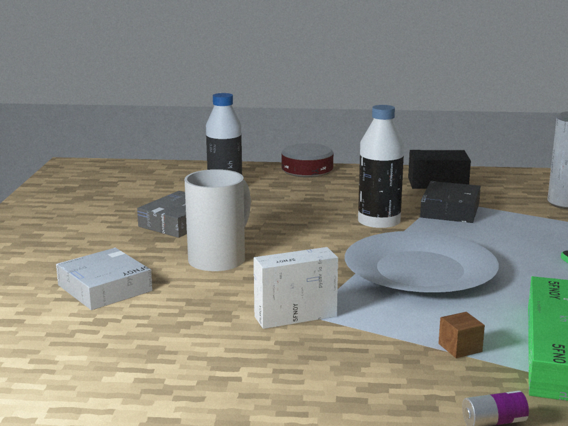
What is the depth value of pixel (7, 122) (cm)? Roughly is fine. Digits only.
530

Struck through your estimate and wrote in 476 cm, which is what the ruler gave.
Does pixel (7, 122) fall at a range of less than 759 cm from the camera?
yes

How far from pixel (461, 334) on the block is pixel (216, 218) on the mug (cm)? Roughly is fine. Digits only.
30

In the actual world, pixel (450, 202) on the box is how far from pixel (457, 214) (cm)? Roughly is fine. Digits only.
2

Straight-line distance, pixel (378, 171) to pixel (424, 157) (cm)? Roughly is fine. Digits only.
18

